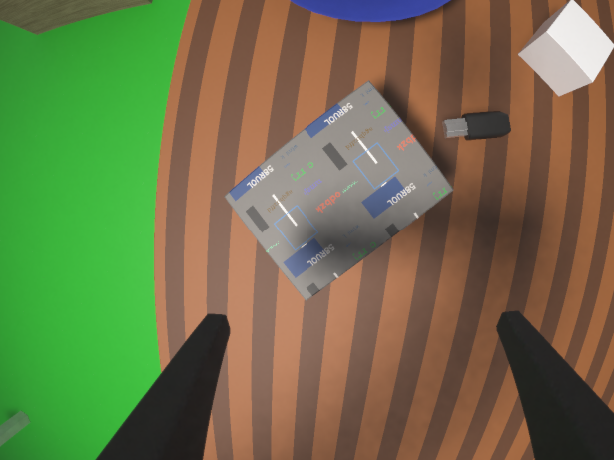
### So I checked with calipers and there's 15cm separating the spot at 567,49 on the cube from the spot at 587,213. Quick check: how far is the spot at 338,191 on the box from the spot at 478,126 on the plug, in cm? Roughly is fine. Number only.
12

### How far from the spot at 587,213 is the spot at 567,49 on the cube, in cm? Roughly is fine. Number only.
15

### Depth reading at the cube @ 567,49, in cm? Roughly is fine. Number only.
17

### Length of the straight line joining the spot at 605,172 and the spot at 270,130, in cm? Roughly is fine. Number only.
31

